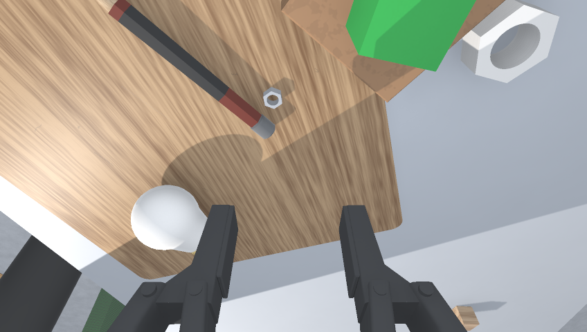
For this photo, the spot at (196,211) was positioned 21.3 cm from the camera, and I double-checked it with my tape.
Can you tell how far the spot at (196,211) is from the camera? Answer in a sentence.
The depth is 21.3 cm.
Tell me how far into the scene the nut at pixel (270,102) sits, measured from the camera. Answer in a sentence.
The camera is 17.9 cm from the nut at pixel (270,102).
